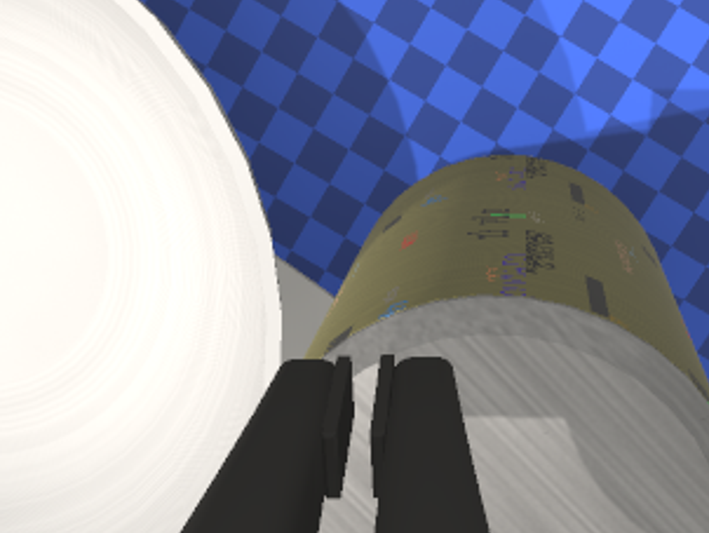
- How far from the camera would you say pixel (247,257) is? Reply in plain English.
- I'd say 0.238 m.
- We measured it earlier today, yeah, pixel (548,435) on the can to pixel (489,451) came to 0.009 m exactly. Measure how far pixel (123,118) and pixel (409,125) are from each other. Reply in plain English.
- Straight line: 0.069 m.
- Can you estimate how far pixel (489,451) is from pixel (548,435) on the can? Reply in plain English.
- It comes to 0.009 m.
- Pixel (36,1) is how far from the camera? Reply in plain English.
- The depth is 0.254 m.
